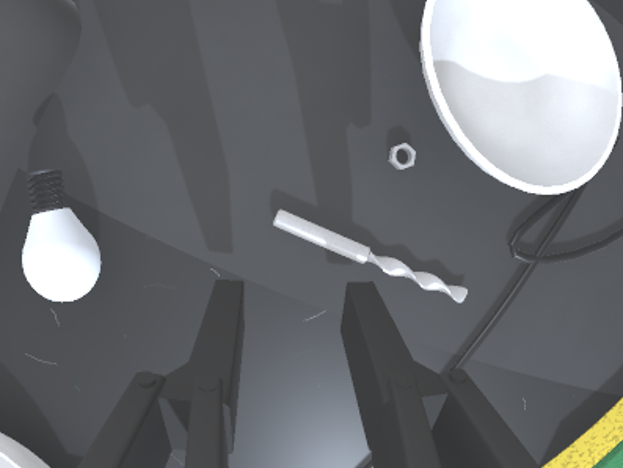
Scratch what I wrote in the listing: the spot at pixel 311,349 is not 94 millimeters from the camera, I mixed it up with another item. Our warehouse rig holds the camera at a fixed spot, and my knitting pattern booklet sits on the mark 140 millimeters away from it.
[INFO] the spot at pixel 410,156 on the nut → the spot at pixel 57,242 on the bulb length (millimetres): 144
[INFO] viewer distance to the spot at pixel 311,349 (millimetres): 163
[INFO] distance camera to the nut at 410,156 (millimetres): 151
